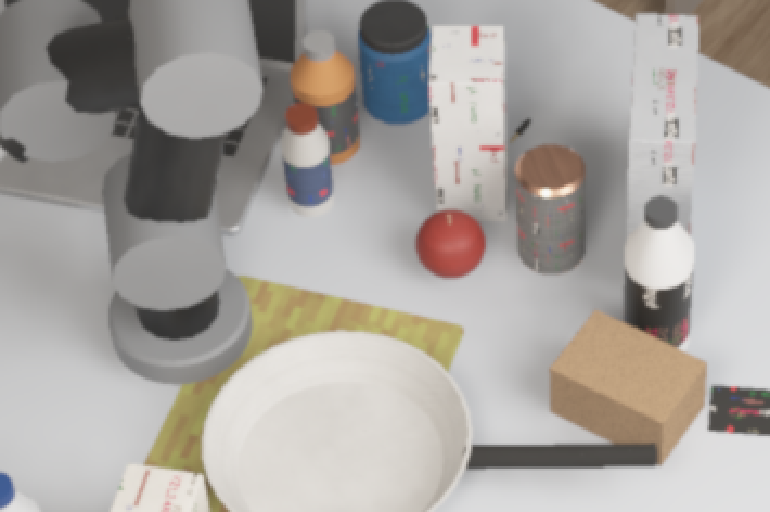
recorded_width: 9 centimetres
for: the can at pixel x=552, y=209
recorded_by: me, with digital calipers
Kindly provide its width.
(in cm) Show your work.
True size = 9.0 cm, as given
So the width is 9.0 cm.
